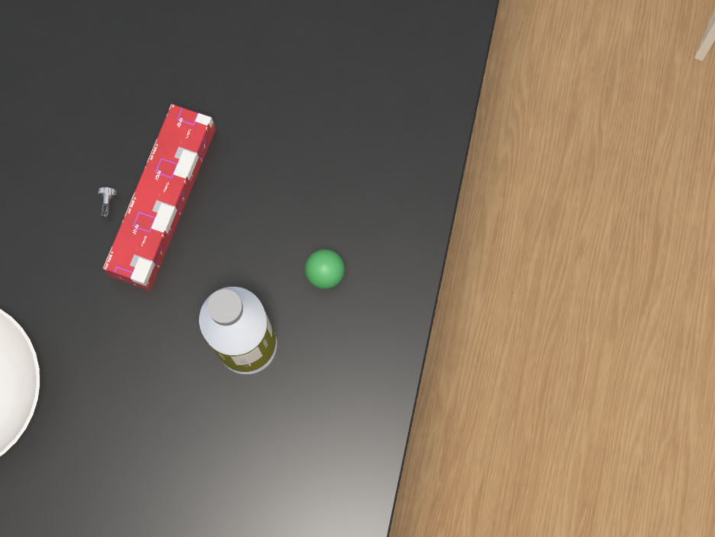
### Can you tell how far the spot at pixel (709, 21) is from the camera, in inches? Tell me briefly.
I'd say 86.4 inches.

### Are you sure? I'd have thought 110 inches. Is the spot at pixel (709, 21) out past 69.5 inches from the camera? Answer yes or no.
Yes.

